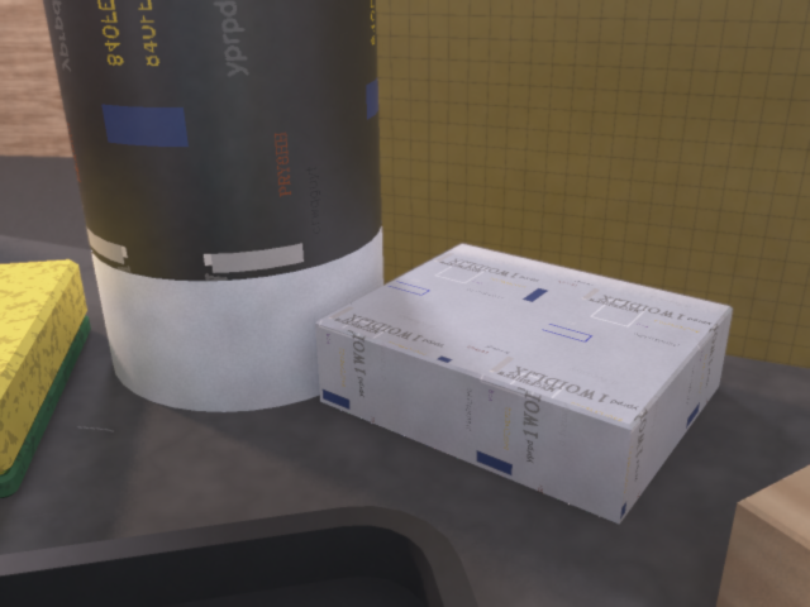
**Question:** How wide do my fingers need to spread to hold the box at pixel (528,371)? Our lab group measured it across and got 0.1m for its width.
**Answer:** 0.1m

